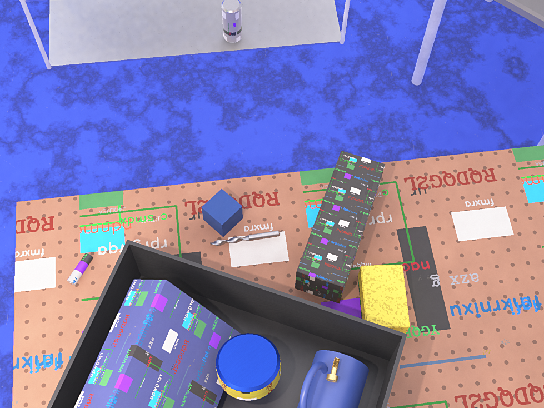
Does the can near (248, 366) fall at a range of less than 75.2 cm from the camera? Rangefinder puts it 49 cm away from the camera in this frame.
Yep
